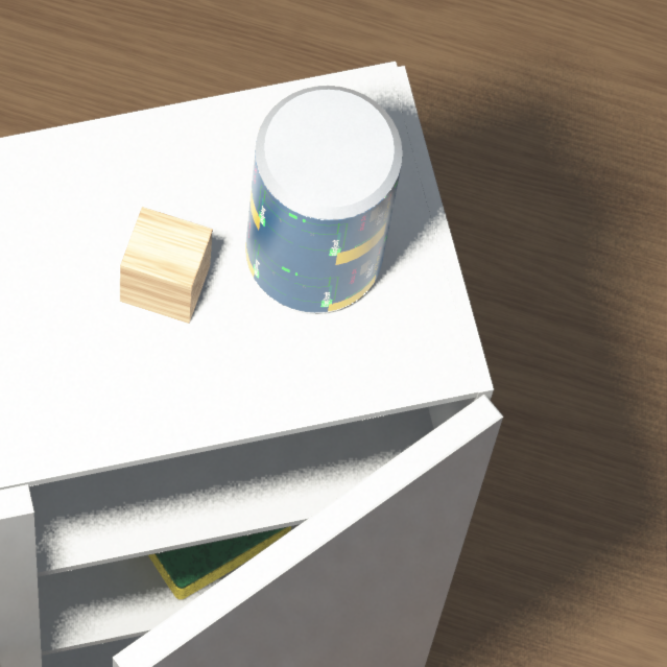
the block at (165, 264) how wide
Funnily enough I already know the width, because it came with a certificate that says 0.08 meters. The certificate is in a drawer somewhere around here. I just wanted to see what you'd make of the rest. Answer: 0.08 meters.
